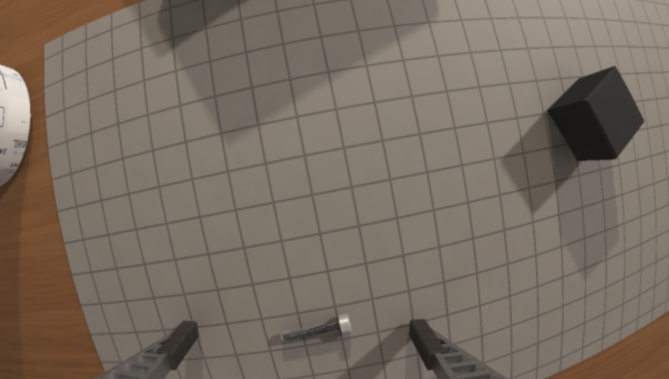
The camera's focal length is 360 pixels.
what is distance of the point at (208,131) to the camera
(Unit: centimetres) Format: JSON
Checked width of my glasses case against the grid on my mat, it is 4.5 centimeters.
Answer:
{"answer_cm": 15.3}
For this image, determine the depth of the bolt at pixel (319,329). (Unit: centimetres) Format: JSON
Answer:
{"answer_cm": 15.3}
